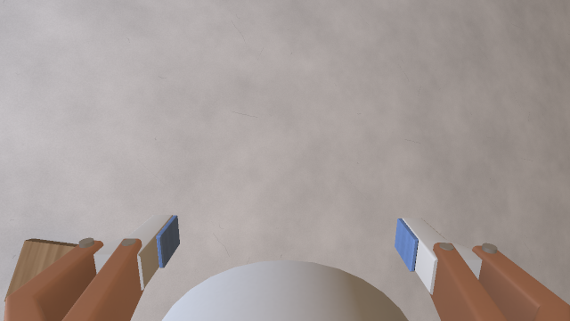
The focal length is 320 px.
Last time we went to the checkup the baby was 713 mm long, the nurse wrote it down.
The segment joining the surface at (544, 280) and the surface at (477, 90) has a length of 247 mm.
